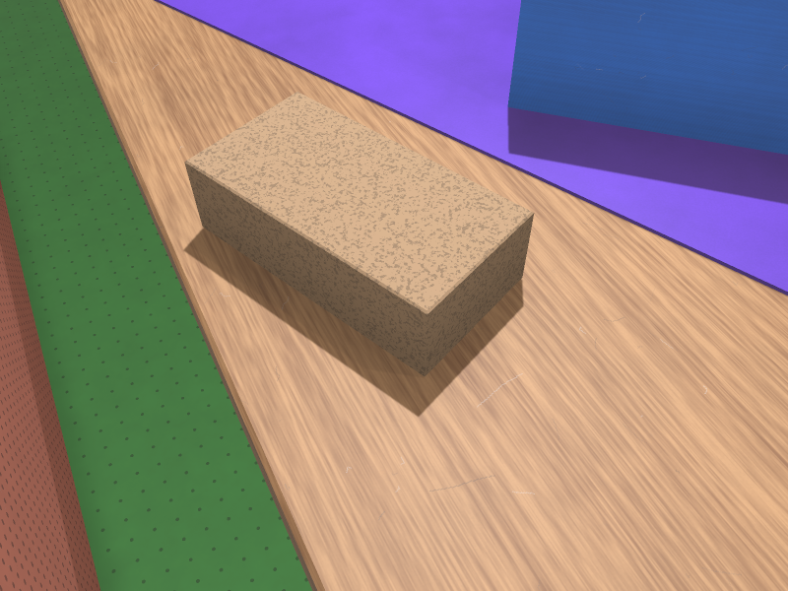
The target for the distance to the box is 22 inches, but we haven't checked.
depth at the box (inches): 10.6
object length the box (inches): 5.1
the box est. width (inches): 2.8
